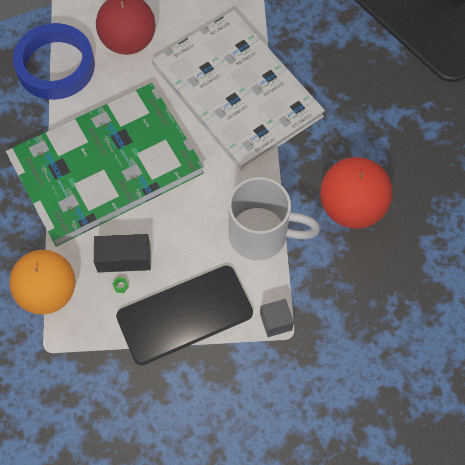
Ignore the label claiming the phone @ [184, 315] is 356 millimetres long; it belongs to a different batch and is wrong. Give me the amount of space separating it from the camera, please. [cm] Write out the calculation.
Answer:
Actual size ≈ 14.6 cm
Edges: (125, 339), (243, 289)
Size in the image = √((243 - 125)² + (339 - 289)²) = 128 px
Focal length ≈ 890 px
Distance = focal length × actual size / size in the image = 890 × 14.6 / 128 = 101.5 cm
